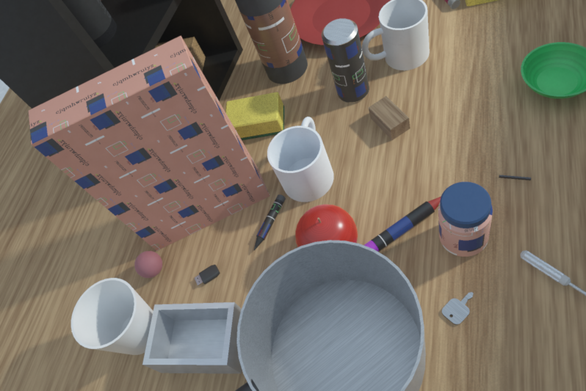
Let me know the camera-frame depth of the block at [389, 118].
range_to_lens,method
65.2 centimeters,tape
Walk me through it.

Distance = 65.2 cm (from the question)
So the depth is 65.2 cm.
